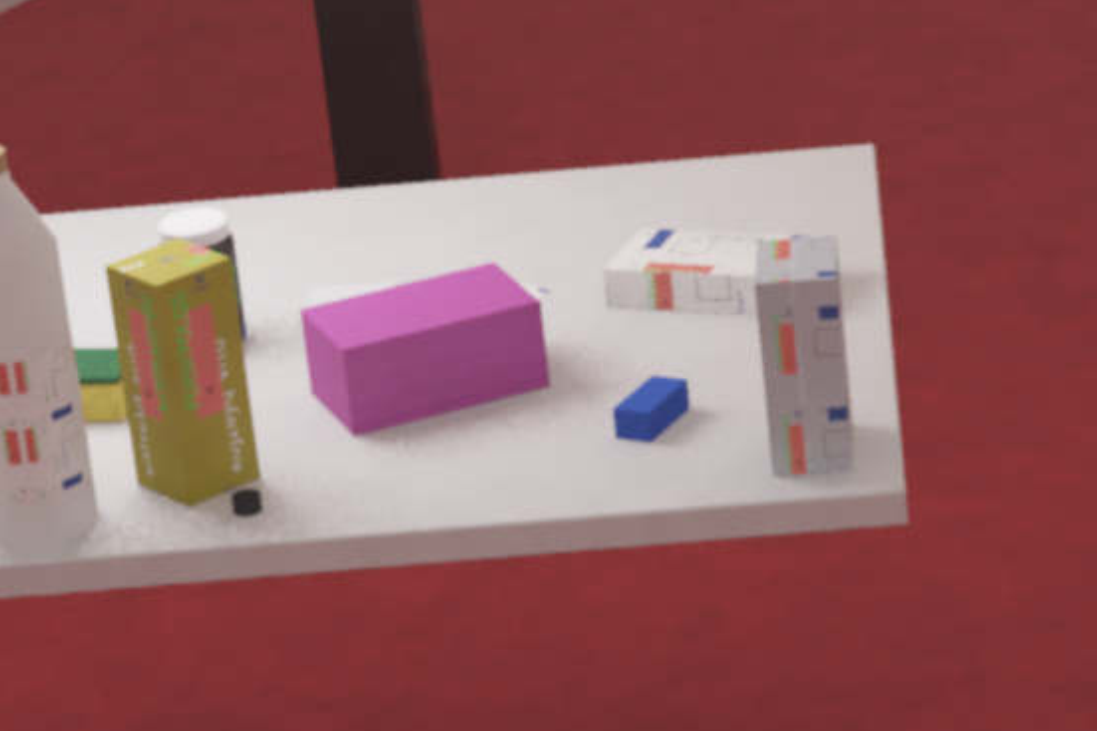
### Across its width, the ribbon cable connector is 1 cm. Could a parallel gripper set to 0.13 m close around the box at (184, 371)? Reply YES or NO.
YES

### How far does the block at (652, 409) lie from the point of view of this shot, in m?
roughly 3.74 m

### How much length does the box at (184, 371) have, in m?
roughly 0.2 m

